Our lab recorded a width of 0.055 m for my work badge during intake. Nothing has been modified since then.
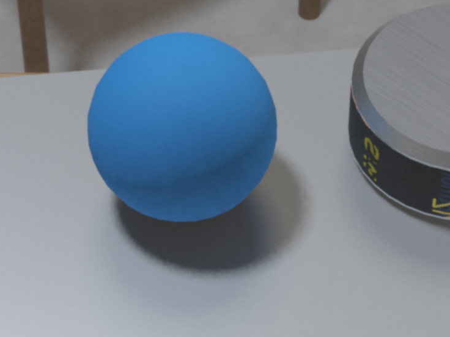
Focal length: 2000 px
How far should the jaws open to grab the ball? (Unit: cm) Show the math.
Distance from the camera: about 69.2 cm
Edge pixels: (87, 126), (276, 126)
Size in pixels = 276 - 87 = 189 px
True size = distance from the camera * size in pixels / focal length = 69.2 * 189 / 2000 = 6.5 cm
